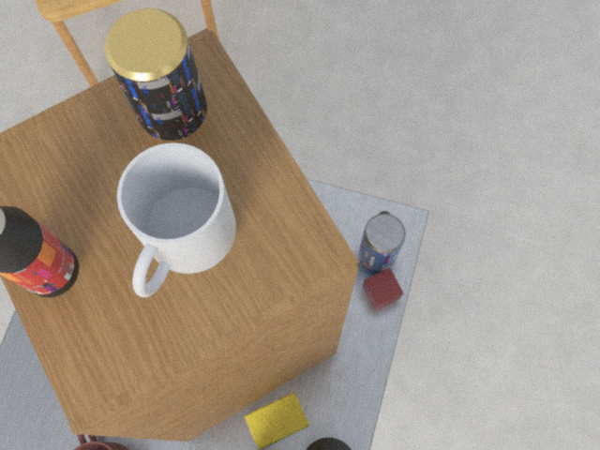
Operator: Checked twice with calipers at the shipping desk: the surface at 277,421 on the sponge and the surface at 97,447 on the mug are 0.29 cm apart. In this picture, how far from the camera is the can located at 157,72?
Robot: Approximately 0.555 meters
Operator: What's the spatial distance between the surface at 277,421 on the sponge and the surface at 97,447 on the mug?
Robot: 0.29 cm can't be right. It looks like about 0.29 meters.
